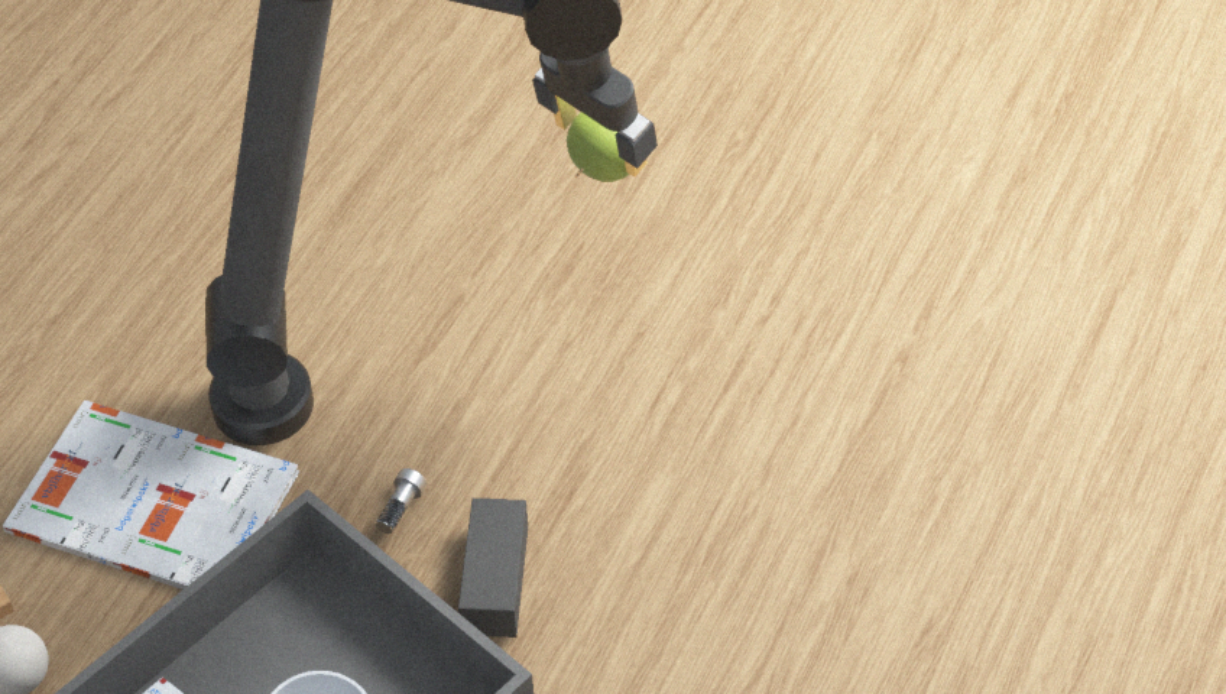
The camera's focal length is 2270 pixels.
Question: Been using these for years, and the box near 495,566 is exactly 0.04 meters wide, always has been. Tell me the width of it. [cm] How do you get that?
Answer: Physical size = 4.0 cm (as stated)
No estimate is needed, so the answer is 4.0 cm.
